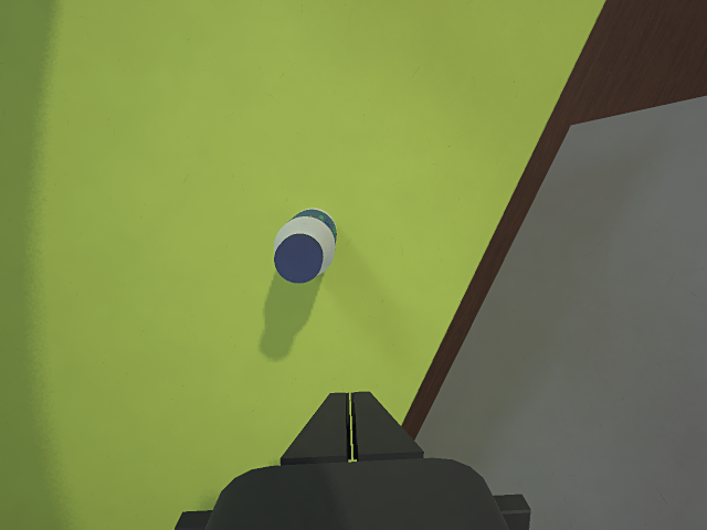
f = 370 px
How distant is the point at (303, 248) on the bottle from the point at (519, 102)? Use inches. 9.6 in
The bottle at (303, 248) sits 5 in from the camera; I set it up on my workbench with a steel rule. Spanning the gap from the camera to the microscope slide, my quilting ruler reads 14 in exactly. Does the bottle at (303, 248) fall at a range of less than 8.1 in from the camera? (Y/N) Y
